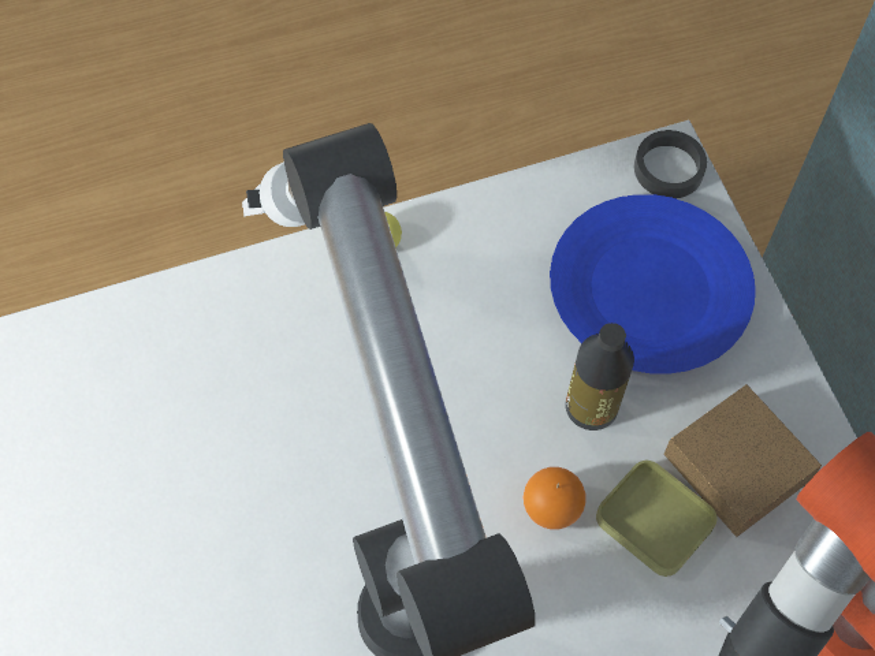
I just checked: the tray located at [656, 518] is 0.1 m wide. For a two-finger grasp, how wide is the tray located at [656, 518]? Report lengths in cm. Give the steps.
Real size = 10.0 cm (your figure)
No estimate is needed, so the answer is 10.0 cm.
